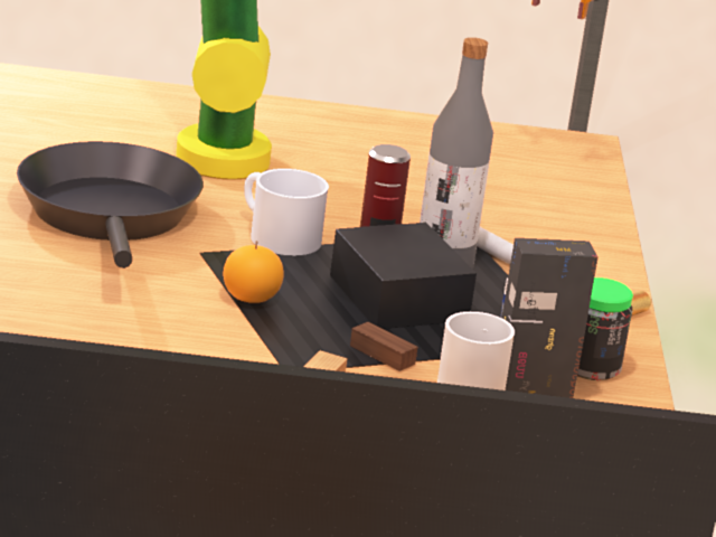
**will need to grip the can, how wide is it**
The span of the can from edge to edge is 0.05 m.

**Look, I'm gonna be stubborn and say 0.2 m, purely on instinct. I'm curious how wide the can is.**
The width of the can is 0.05 m.

